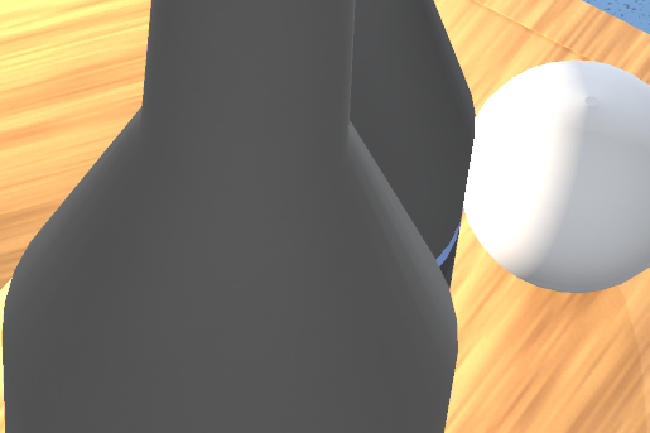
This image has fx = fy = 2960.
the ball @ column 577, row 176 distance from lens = 694 millimetres
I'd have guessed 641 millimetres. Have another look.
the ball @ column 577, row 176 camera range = 694 millimetres
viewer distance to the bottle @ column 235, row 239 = 446 millimetres
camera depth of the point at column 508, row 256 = 711 millimetres
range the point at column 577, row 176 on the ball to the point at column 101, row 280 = 252 millimetres
